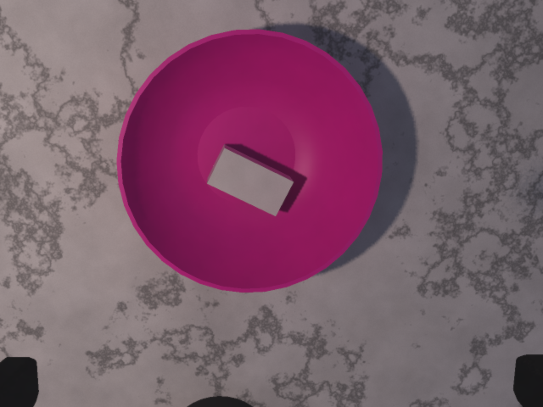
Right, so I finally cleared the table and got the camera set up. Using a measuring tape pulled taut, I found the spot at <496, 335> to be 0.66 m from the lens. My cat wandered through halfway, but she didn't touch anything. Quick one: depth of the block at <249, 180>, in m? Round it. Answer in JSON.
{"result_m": 0.56}
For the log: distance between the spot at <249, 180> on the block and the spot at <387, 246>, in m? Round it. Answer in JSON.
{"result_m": 0.17}
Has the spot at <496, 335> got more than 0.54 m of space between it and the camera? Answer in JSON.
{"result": true}
